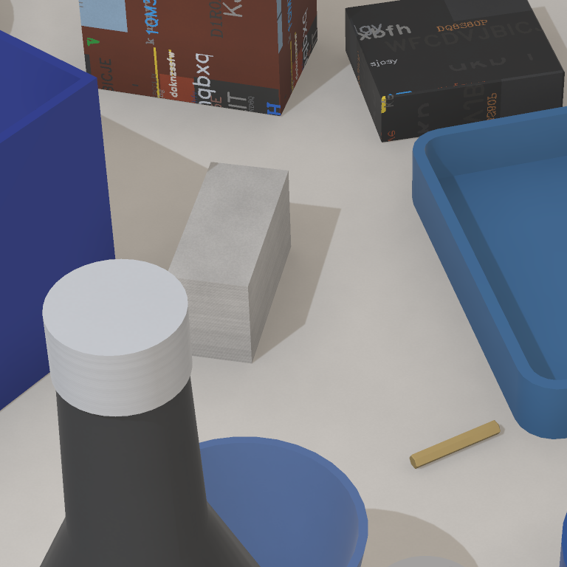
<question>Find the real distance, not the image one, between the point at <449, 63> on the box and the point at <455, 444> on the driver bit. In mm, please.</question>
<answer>219 mm.</answer>
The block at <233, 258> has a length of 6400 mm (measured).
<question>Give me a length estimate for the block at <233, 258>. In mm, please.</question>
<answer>It looks closer to 84 mm, so I'd double-check that 6400 mm.</answer>
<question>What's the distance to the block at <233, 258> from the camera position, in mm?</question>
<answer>869 mm.</answer>
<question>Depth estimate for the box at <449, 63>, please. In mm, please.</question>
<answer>987 mm.</answer>
